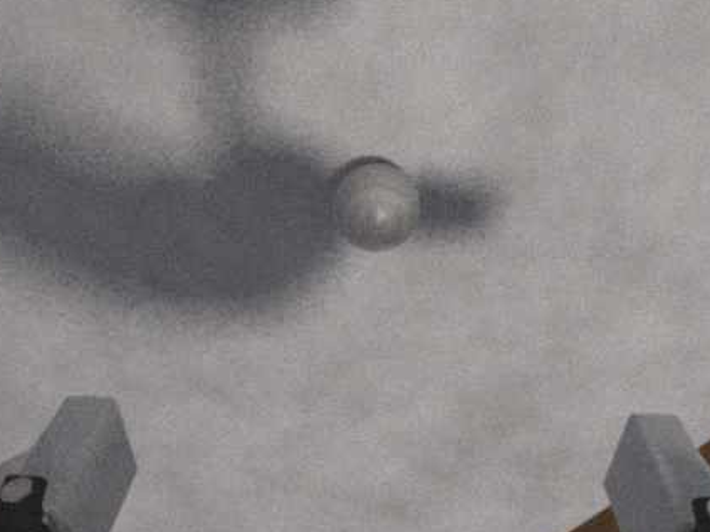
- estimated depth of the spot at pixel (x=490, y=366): 13.2 inches.
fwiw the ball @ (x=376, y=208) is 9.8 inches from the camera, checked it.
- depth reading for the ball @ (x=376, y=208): 9.8 inches.
